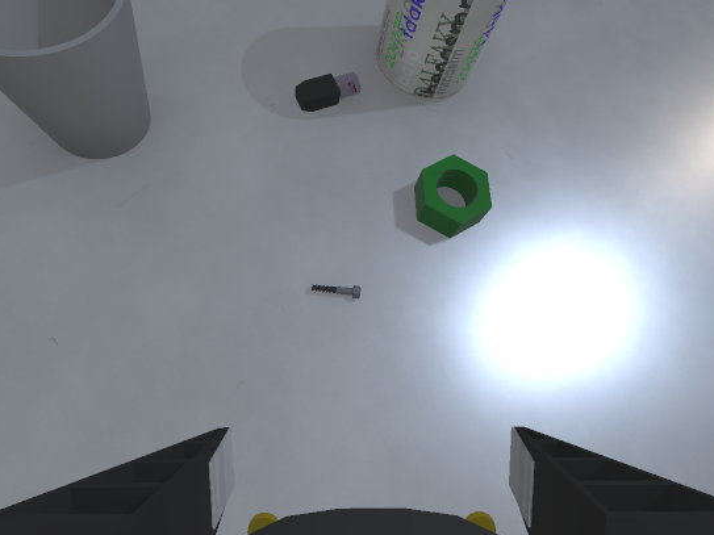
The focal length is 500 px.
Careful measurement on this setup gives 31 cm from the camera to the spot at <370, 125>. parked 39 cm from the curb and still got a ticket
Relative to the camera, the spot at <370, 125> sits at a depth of 31 cm.
